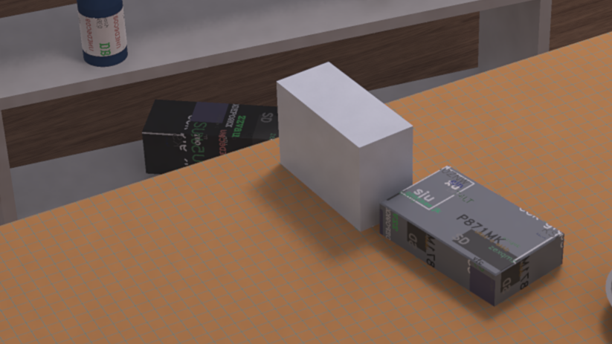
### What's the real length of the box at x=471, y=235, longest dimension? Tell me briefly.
The true length of the box at x=471, y=235, not its pixel size, is 9.8 cm.

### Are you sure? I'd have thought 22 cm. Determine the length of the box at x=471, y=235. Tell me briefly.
The span of the box at x=471, y=235 along its longest direction is 9.8 cm.

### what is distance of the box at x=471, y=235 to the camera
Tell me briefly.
Measured from the camera, the box at x=471, y=235 is 103.7 cm away.

